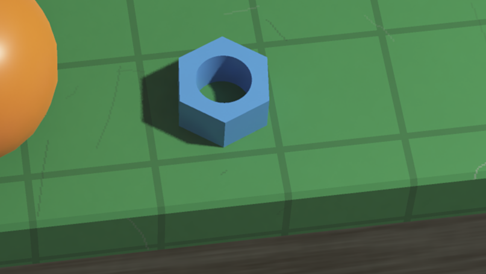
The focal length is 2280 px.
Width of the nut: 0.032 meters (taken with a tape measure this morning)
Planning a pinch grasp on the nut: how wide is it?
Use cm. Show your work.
Physical size ≈ 3.2 cm (from the question)
Answer: 3.2 cm
